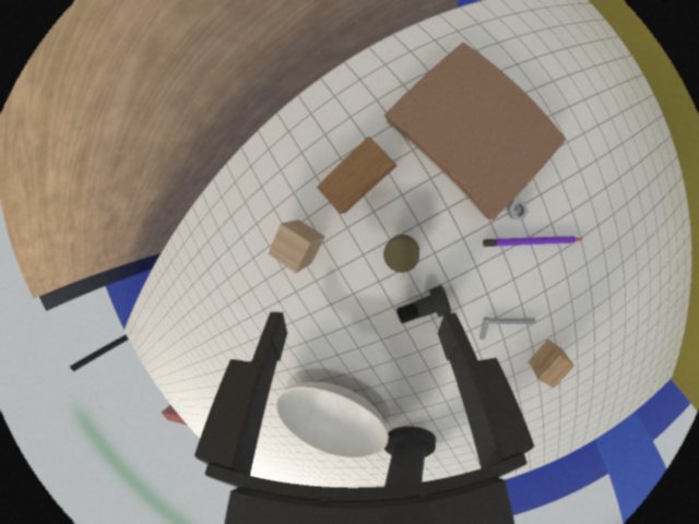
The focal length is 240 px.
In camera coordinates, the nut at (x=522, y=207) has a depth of 0.19 m.
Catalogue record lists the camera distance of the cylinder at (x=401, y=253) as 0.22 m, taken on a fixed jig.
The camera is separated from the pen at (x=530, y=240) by 0.19 m.
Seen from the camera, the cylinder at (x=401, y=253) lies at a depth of 0.22 m.
